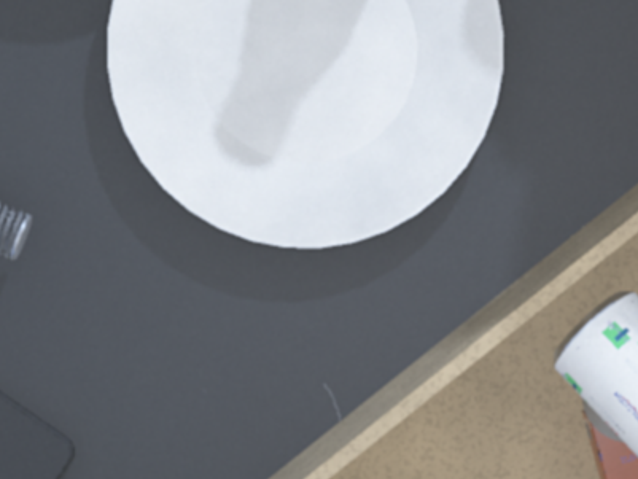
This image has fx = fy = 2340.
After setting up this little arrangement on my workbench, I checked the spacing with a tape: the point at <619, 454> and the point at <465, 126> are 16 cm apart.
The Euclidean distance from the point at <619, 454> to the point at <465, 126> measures 16 cm.
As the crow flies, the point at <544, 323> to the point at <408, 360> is 6 cm.
